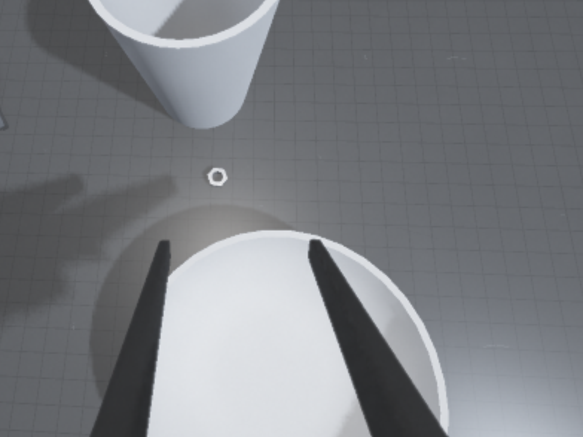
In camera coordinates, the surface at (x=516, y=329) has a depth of 23.4 centimeters.
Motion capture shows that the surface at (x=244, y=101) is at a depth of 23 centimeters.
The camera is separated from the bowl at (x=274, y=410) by 20.6 centimeters.
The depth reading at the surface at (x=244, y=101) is 23 centimeters.
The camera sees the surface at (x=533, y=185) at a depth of 24.9 centimeters.
